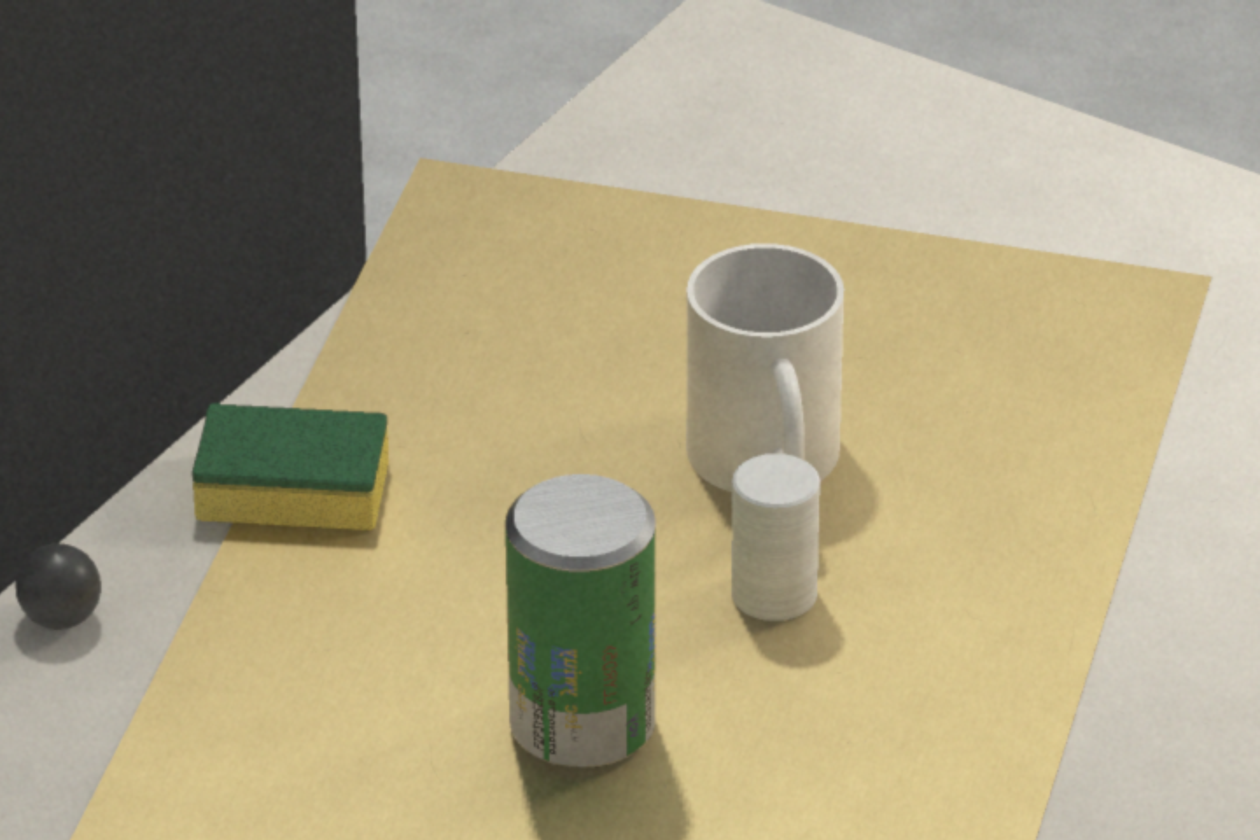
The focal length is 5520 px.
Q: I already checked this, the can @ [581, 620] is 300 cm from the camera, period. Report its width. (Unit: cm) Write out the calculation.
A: Depth = 300.0 cm (given)
Endpoints: (508, 621), (655, 621)
Apparent size = 655 - 508 = 147 px
Real size = depth · apparent size / focal length = 300.0 · 147 / 5520 = 8.0 cm
